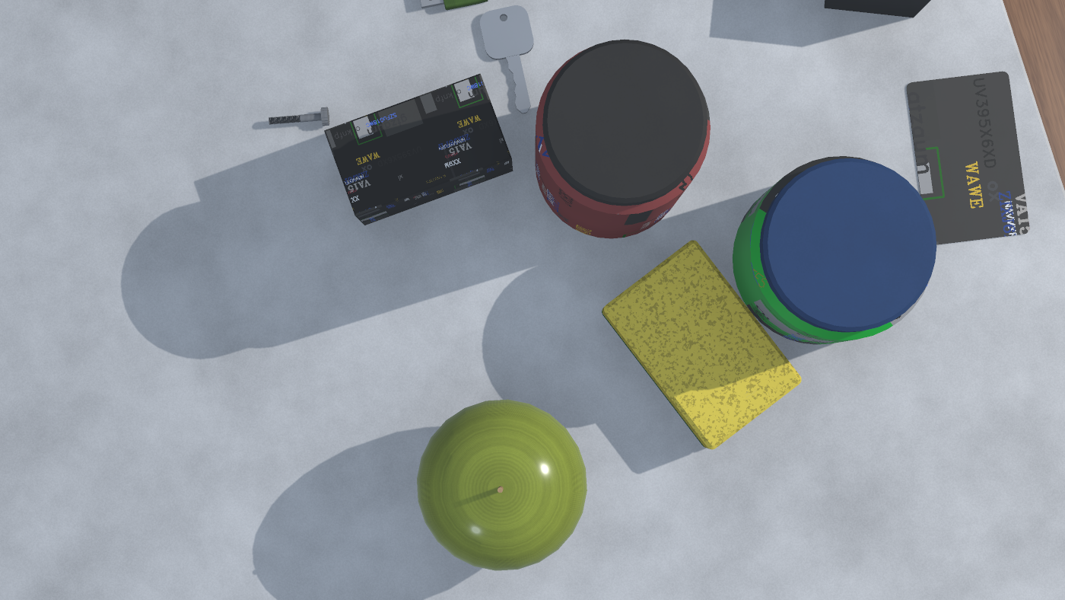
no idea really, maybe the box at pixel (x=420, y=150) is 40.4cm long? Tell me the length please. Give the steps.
Distance from the camera ≈ 84.0 cm
Opposite edges: (341, 179), (498, 121)
Size in the image = √((498 − 341)² + (179 − 121)²) = 167 px
Focal length ≈ 1710 px
Actual size = distance from the camera × size in the image / focal length = 84.0 × 167 / 1710 = 8.2 cm
